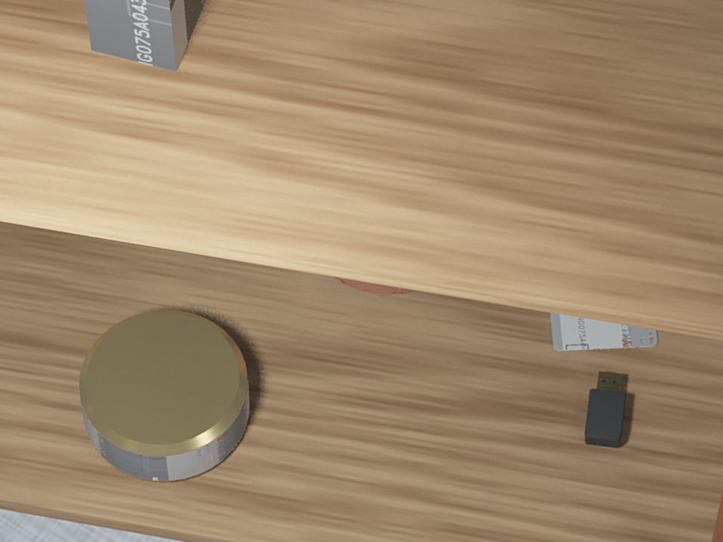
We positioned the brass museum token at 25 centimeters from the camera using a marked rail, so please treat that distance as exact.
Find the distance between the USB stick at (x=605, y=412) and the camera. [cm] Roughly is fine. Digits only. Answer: 148
